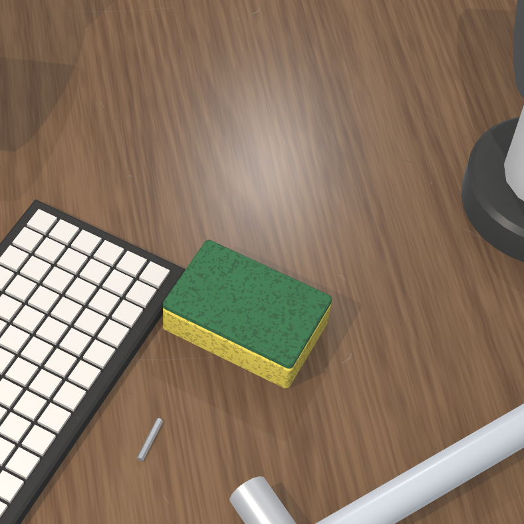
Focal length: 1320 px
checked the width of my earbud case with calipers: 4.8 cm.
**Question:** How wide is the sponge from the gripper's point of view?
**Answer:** 7.2 cm

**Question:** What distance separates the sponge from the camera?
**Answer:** 90.4 cm

